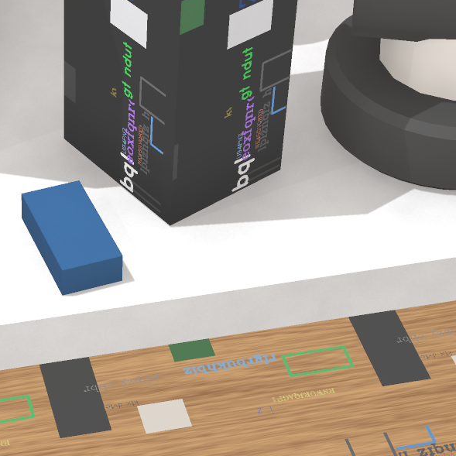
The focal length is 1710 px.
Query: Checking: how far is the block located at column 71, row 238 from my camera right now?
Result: Approx. 0.714 m
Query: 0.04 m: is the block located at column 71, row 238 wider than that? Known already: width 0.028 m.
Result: No
